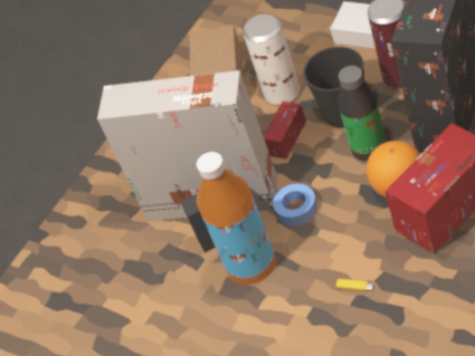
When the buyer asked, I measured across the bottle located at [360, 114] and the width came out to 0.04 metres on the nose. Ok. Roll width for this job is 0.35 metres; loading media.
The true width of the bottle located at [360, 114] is 0.04 metres.
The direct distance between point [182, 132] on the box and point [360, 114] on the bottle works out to 0.19 metres.
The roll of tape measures 0.05 metres across.
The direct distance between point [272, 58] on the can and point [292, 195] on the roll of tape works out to 0.16 metres.
